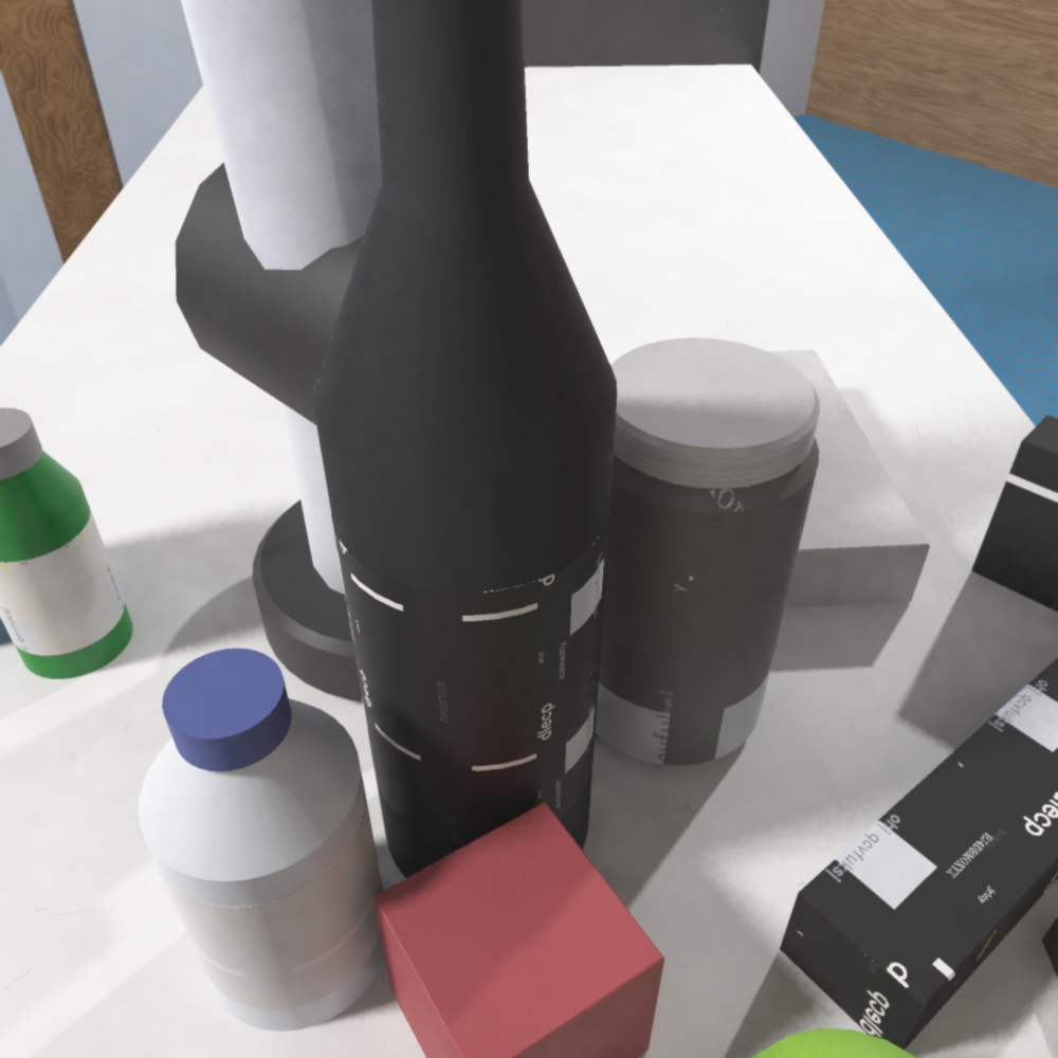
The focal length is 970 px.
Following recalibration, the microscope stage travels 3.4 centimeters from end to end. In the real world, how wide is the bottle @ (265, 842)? 5.8 centimeters
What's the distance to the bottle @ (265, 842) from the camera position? 24.8 centimeters
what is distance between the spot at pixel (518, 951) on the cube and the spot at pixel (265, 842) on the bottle 7.4 centimeters
